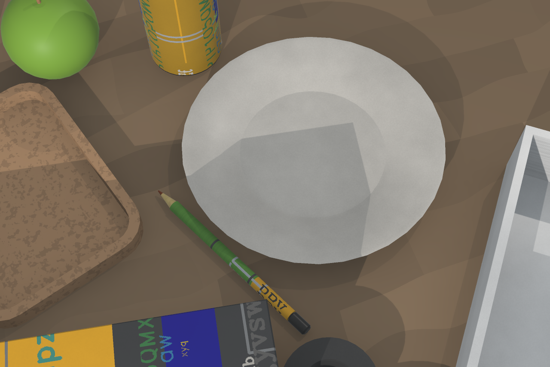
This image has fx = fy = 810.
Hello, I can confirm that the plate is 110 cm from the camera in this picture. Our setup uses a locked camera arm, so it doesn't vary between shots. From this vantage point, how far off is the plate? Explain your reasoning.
Distance from the camera = 110.0 cm (given)
Answer: 110.0 cm
